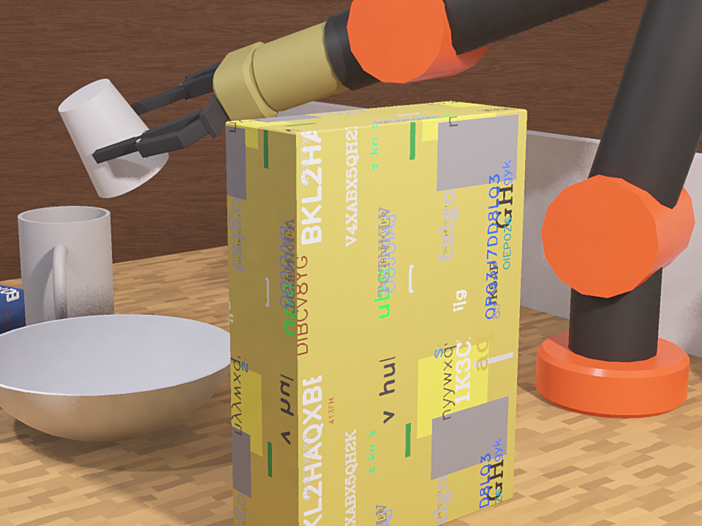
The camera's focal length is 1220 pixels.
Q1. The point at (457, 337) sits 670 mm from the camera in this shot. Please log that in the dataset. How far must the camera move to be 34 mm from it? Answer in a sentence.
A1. That would be 636 mm.

